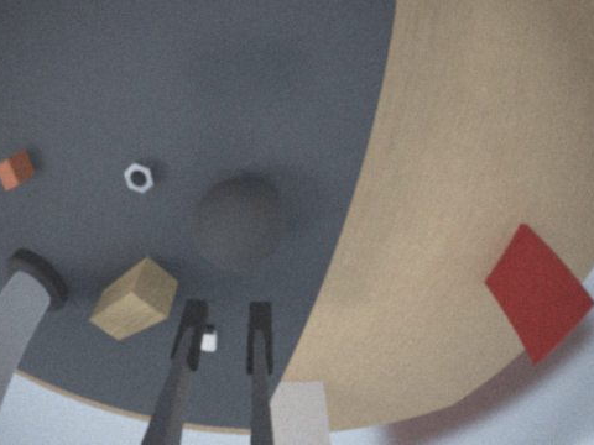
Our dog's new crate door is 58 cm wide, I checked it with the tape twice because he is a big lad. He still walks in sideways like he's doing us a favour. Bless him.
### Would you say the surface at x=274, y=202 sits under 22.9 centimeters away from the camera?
Yep

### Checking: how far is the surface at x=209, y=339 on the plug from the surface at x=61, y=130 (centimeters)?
Approx. 24.9 centimeters

